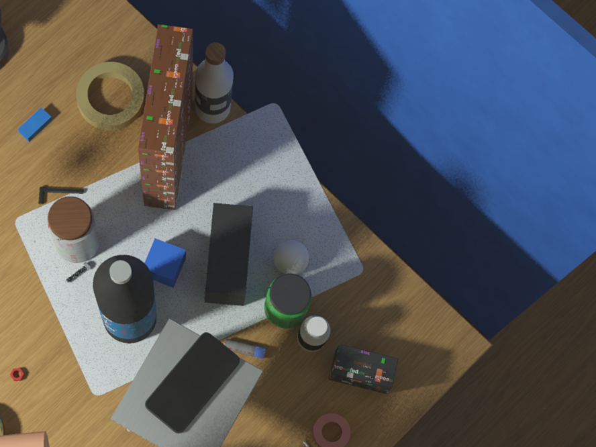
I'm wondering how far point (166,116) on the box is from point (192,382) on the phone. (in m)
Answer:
0.39 m.
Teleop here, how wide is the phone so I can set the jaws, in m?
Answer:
0.07 m.
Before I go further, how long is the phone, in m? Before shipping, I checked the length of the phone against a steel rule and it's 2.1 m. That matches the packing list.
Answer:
It looks closer to 0.14 m, so I'd double-check that 2.1 m.
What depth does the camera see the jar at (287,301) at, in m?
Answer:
2.02 m.
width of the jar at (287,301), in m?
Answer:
0.07 m.
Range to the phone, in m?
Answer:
1.92 m.
